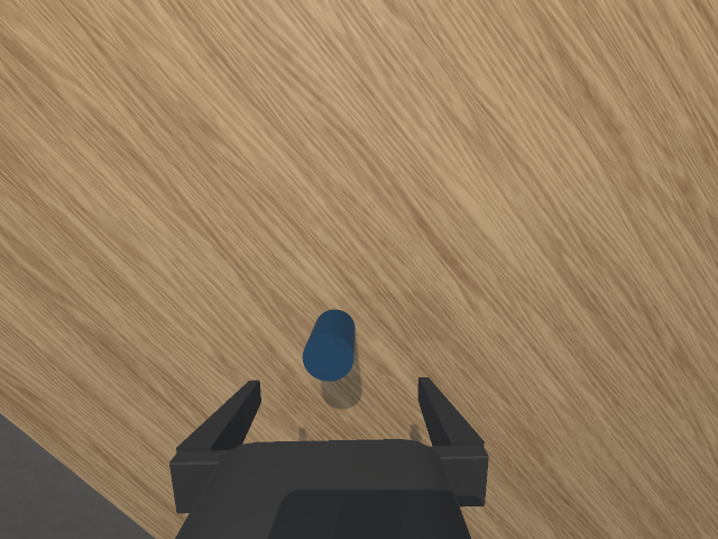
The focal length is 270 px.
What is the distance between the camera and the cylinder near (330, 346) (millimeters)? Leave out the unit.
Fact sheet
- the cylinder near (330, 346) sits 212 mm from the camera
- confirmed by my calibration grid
212
